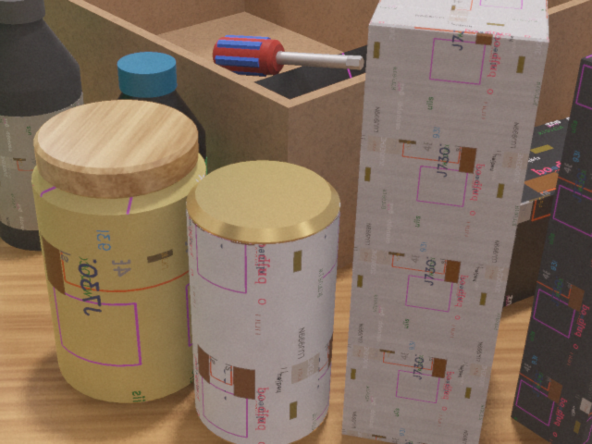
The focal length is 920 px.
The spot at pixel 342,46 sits 85.4 cm from the camera.
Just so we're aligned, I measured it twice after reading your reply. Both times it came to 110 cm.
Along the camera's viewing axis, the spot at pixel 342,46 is 110 cm out.
